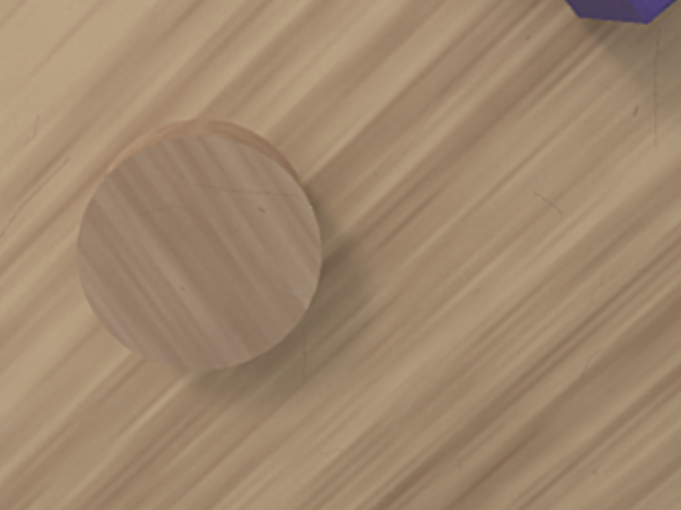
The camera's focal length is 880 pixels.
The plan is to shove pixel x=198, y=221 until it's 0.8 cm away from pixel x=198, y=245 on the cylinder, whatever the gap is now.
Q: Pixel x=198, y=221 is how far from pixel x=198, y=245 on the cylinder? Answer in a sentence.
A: My estimate is 0.6 cm.
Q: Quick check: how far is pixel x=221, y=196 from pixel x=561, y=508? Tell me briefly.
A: ~14.7 cm
